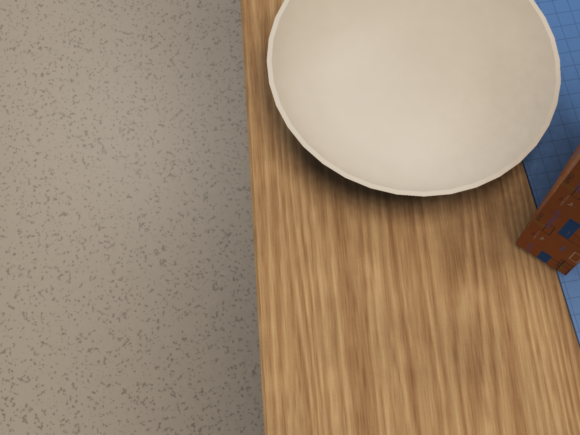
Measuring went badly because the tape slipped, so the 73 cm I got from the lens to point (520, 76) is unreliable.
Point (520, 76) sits 59.3 cm from the camera.
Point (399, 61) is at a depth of 61.1 cm.
